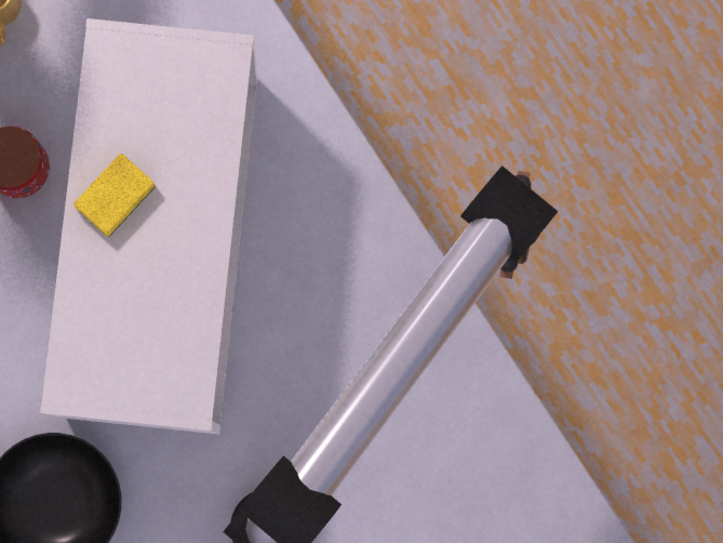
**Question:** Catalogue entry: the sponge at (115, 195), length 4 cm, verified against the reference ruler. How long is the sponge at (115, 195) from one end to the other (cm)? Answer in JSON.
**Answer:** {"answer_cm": 4}

